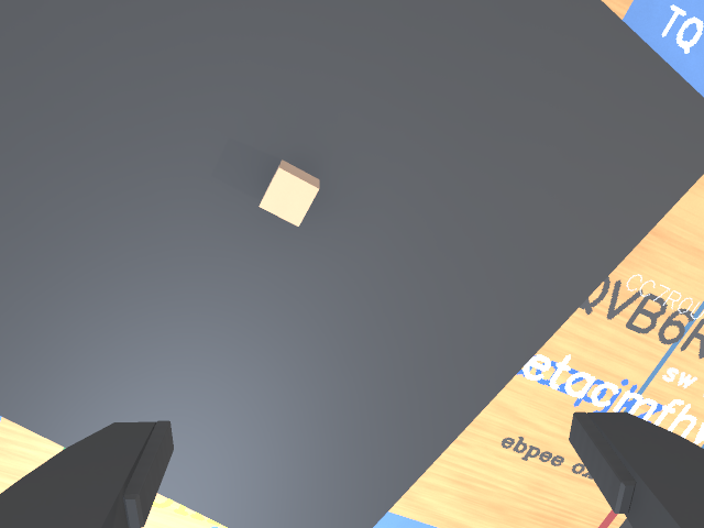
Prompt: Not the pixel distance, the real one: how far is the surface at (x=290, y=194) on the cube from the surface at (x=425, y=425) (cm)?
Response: 18.7 centimeters

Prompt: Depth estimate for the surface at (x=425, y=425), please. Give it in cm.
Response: 37.1 centimeters

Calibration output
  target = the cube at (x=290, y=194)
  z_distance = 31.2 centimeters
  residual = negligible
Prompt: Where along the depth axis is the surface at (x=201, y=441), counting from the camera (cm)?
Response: 39.9 centimeters

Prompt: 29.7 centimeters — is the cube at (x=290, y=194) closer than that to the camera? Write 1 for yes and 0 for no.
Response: 0

